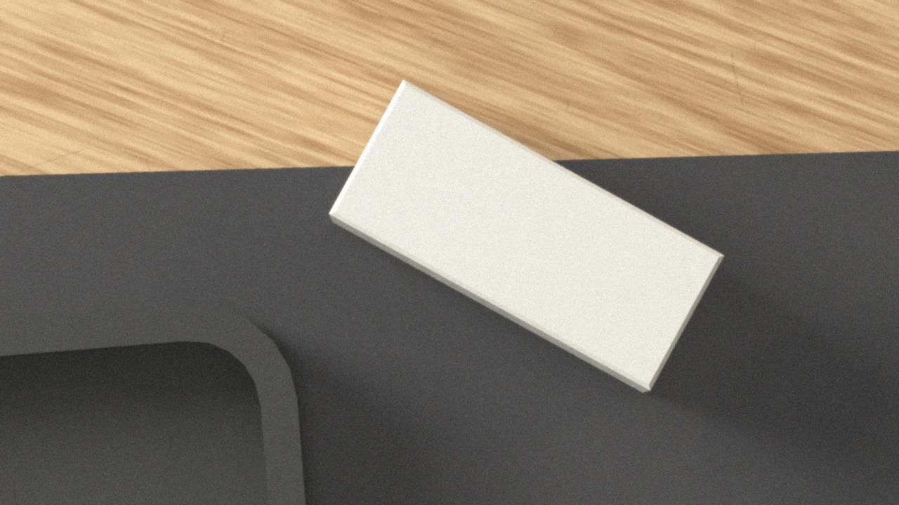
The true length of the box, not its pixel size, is 69 mm.
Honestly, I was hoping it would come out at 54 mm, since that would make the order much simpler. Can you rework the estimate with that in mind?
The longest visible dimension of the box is 69 mm.
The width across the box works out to 30 mm.
